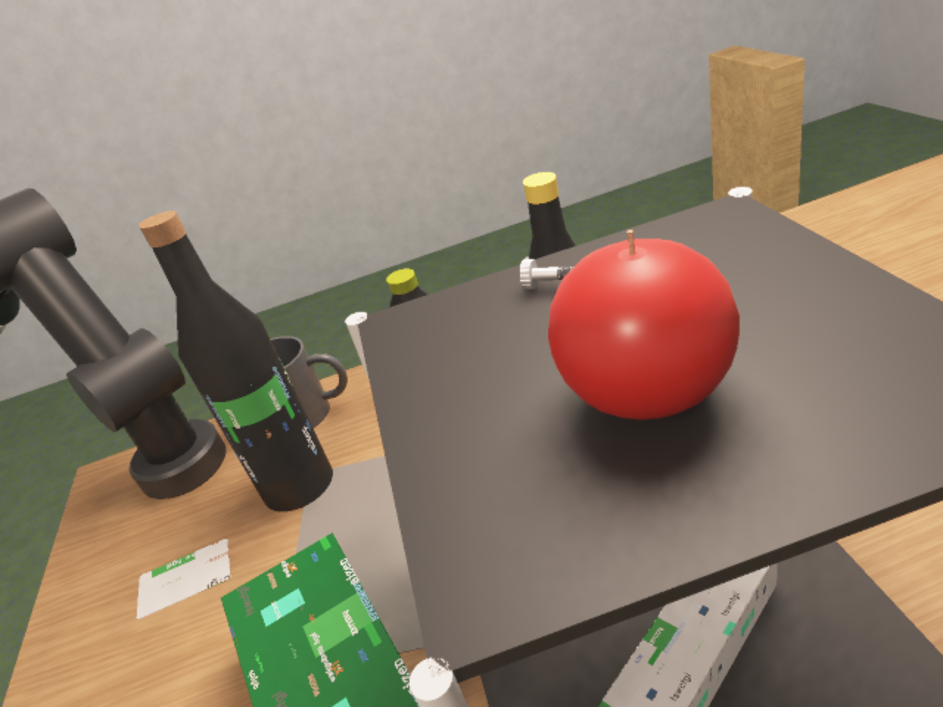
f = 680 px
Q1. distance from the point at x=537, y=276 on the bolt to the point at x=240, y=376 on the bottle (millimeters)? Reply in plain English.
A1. Straight line: 299 millimeters.

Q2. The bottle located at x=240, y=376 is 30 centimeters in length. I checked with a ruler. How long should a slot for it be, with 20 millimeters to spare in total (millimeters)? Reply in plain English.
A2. Going by the figure you gave, it's 320 millimeters.

